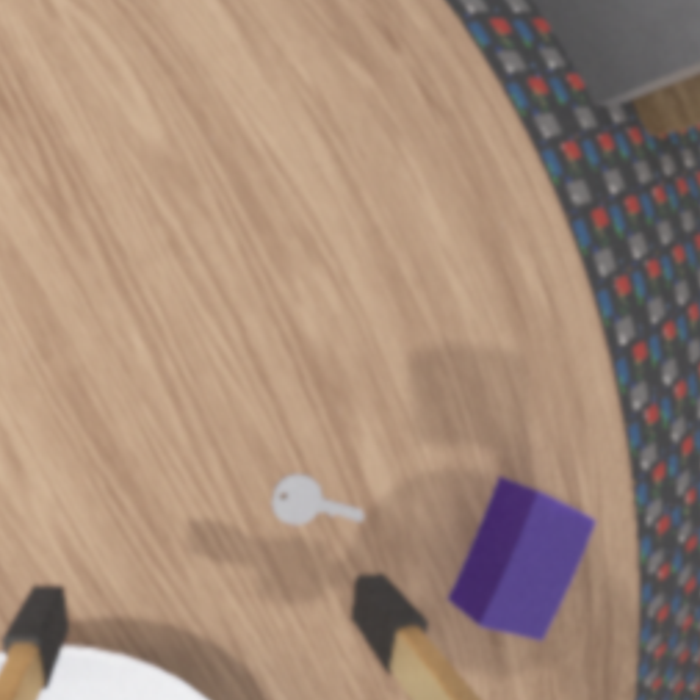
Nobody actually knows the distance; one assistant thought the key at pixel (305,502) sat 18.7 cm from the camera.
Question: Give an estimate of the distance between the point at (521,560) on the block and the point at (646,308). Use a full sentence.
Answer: From the point at (521,560) on the block to the point at (646,308) it is 153.2 cm.

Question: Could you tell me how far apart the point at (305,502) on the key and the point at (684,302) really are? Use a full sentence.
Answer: From the point at (305,502) on the key to the point at (684,302) it is 185.1 cm.

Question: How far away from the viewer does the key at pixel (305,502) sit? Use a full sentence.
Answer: The camera depth at the key at pixel (305,502) is 24.9 cm.

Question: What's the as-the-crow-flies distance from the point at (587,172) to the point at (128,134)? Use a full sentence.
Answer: The Euclidean distance from the point at (587,172) to the point at (128,134) measures 152 cm.

